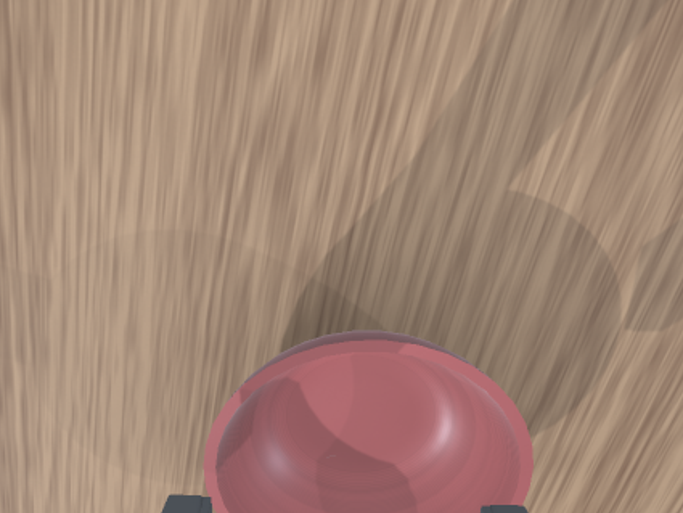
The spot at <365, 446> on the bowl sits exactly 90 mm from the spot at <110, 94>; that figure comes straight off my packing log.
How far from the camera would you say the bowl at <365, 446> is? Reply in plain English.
Seen from the camera, the bowl at <365, 446> lies at a depth of 143 mm.
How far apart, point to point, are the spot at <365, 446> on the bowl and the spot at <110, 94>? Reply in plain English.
The Euclidean distance from the spot at <365, 446> on the bowl to the spot at <110, 94> measures 90 mm.
